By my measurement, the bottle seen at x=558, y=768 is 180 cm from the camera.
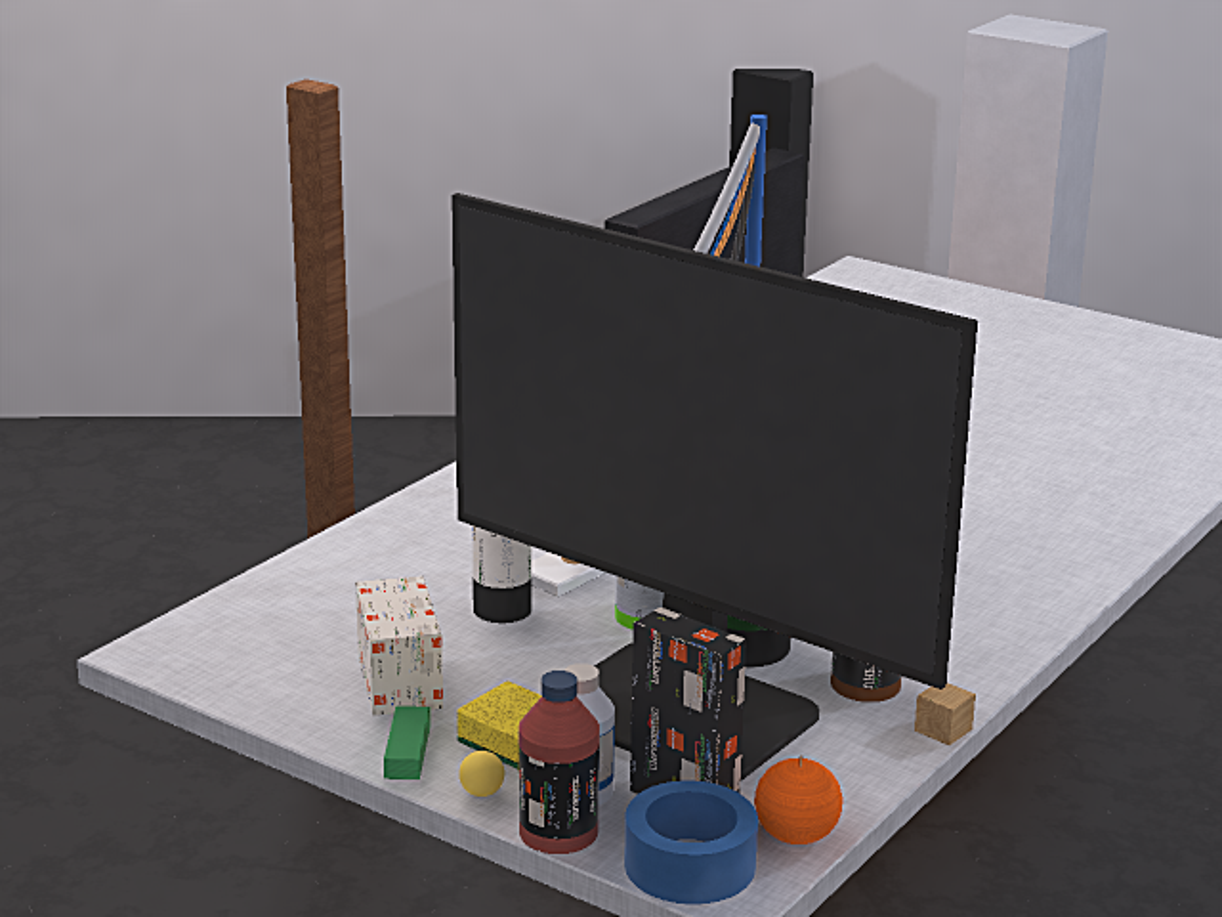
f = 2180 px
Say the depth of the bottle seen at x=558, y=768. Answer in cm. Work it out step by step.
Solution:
Depth ≈ 180.0 cm (given)
So the depth is 180.0 cm.
